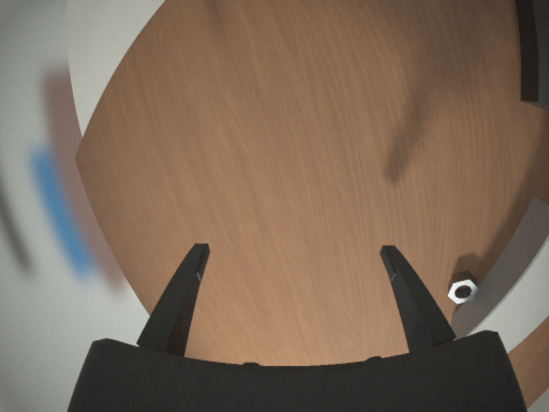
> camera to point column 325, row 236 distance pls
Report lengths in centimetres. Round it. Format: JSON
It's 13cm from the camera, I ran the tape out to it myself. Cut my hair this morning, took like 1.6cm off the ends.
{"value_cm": 13}
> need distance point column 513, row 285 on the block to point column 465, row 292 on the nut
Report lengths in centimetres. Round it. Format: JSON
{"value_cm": 4}
